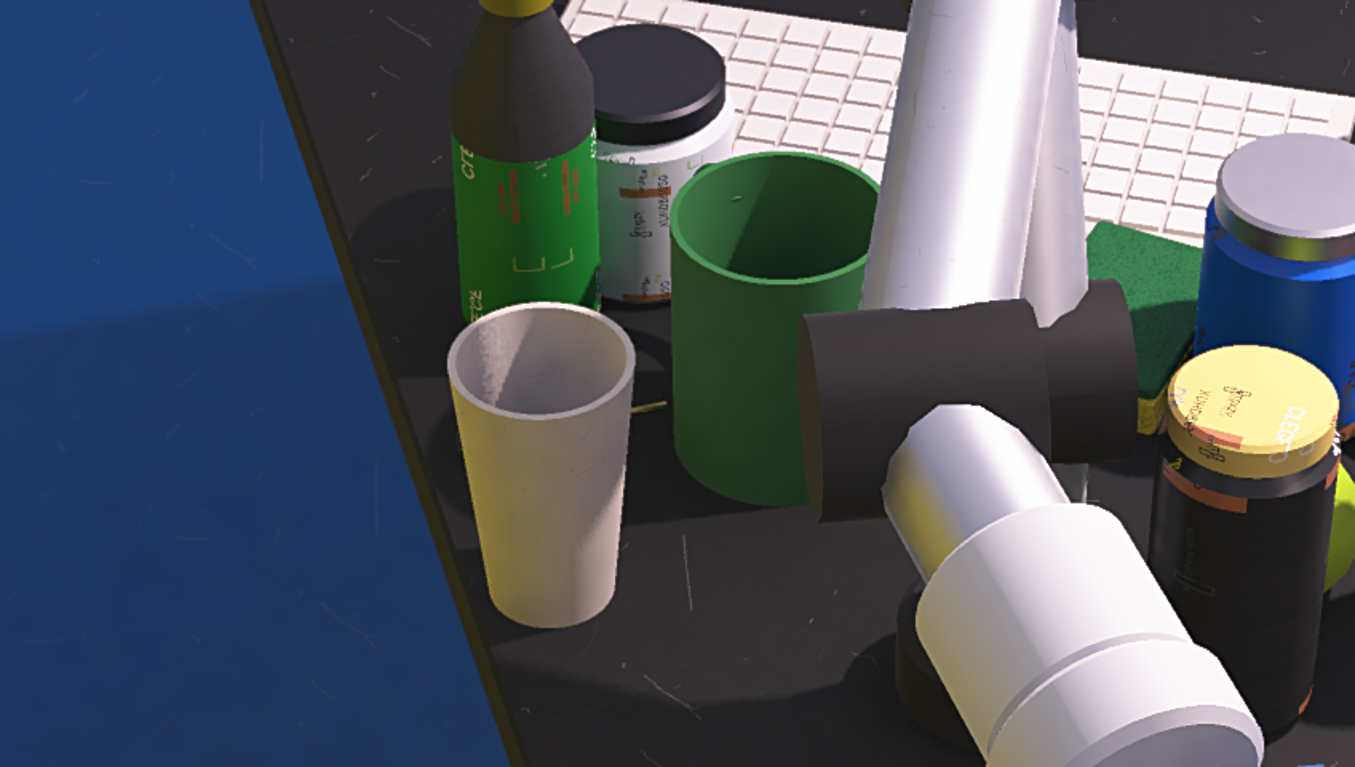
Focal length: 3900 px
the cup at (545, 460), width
Approx. 0.06 m.
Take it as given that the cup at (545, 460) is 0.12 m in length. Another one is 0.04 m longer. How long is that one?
0.16 m.
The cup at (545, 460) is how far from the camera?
Approx. 1.37 m.
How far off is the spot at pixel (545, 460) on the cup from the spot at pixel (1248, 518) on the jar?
Approx. 0.25 m.
